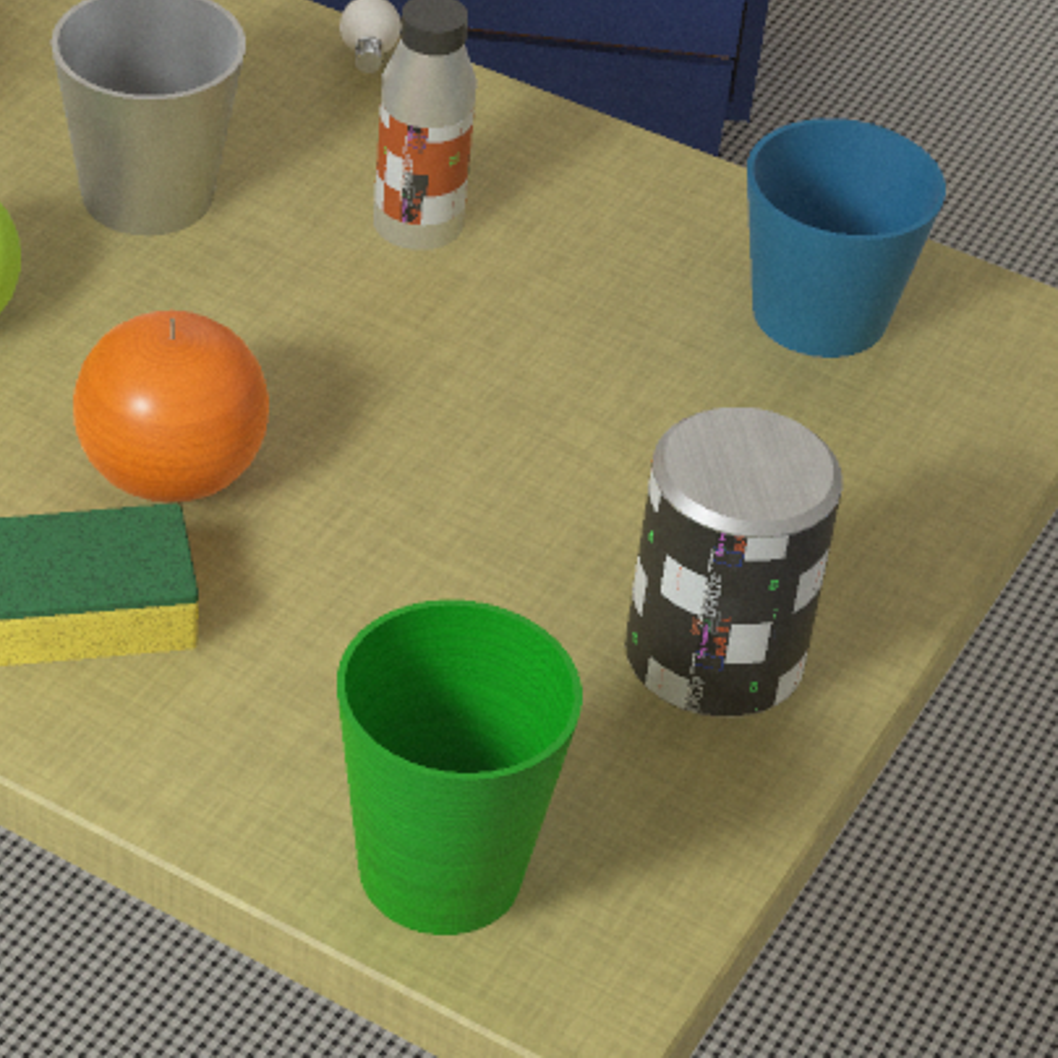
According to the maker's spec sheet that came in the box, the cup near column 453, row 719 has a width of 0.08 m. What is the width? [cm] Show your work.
Physical size = 8.0 cm (from the question)
There's nothing to calculate: the width is 8.0 cm.
